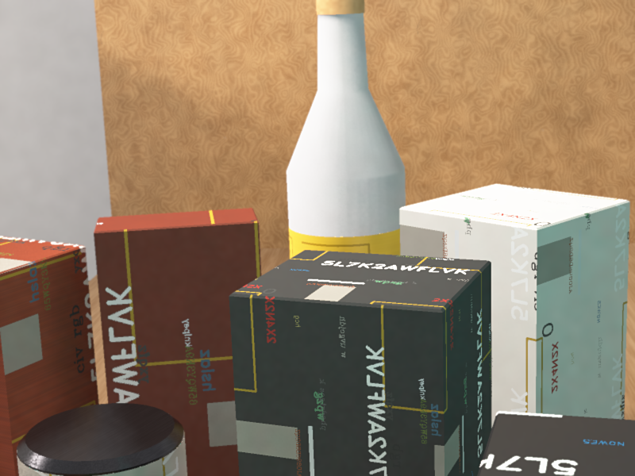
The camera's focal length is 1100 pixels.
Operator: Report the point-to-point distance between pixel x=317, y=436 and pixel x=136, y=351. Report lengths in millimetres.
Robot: The direct distance between pixel x=317, y=436 and pixel x=136, y=351 works out to 240 mm.
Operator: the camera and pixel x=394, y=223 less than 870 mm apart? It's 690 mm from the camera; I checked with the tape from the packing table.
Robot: yes
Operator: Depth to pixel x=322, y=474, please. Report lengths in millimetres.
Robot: The depth of pixel x=322, y=474 is 372 mm.
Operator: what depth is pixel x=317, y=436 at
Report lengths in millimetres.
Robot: Measured from the camera, pixel x=317, y=436 is 369 mm away.
